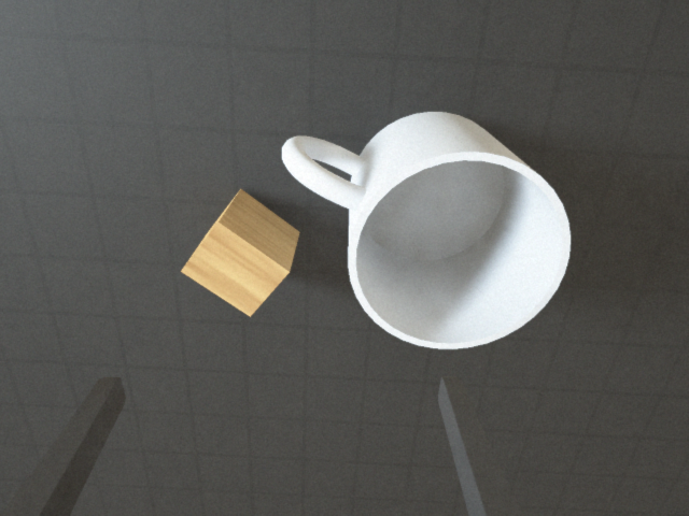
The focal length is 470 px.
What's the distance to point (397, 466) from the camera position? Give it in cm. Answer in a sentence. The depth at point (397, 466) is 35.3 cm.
The camera sees point (397, 466) at a depth of 35.3 cm.

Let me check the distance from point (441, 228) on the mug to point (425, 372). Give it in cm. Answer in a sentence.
The distance from point (441, 228) on the mug to point (425, 372) is 10.5 cm.

